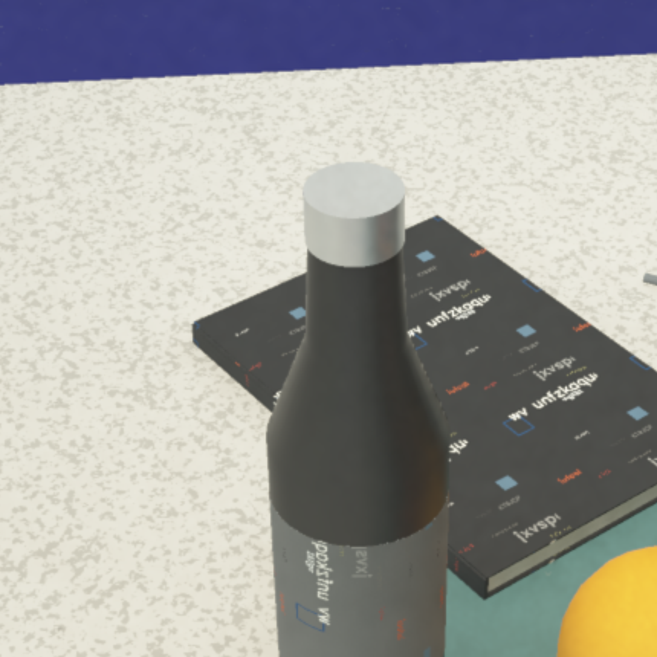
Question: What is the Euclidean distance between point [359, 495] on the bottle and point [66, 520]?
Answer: 0.23 metres

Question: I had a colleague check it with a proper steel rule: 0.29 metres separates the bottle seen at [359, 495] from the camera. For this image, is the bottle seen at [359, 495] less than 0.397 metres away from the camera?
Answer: Yep

